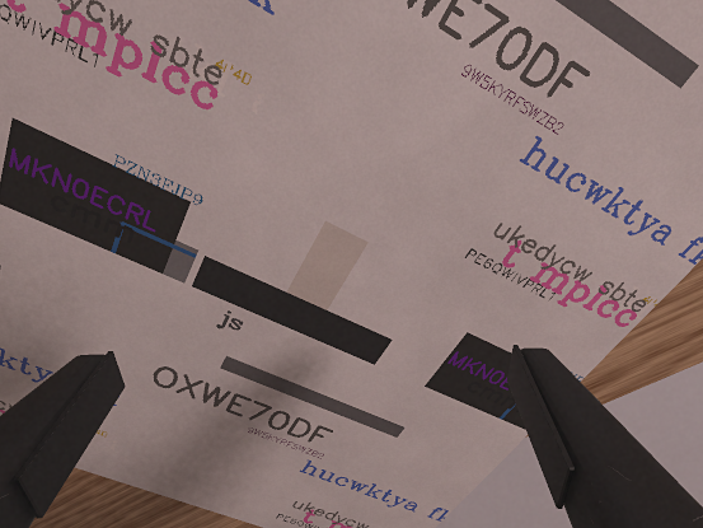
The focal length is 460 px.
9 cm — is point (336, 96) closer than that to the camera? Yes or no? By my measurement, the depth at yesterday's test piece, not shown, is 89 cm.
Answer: No.
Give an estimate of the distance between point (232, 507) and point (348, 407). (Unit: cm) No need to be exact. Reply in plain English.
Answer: approx 8 cm
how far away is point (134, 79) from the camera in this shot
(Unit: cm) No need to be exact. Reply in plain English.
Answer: Roughly 12 cm from the viewpoint.
